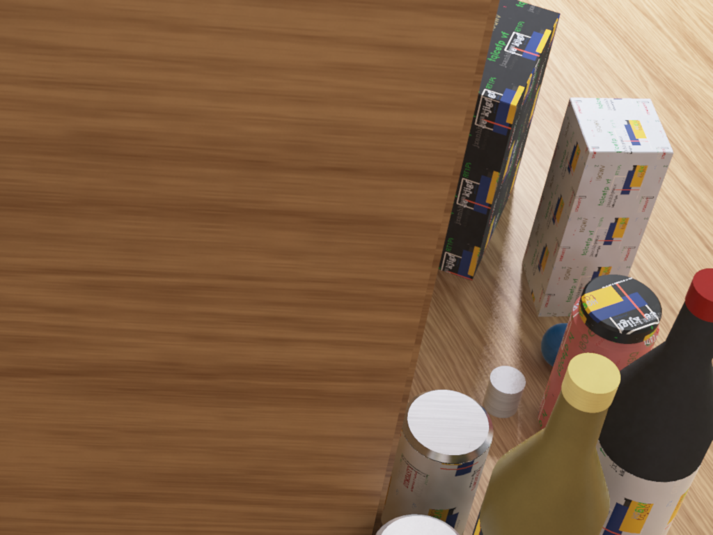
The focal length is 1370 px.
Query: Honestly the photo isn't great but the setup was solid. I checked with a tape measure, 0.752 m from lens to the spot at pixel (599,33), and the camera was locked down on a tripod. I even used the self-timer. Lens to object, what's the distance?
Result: The depth of the spot at pixel (599,33) is 0.752 m.
